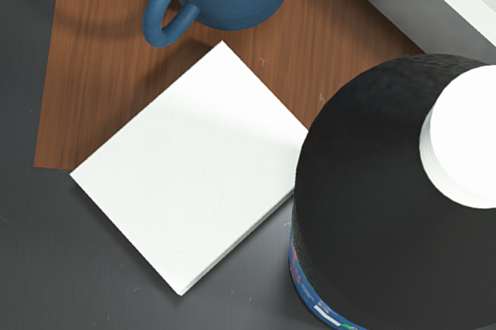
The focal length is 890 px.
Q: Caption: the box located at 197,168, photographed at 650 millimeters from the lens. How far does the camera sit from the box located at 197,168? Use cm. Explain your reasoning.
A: Distance from the camera = 65.0 cm (given)
So the depth is 65.0 cm.
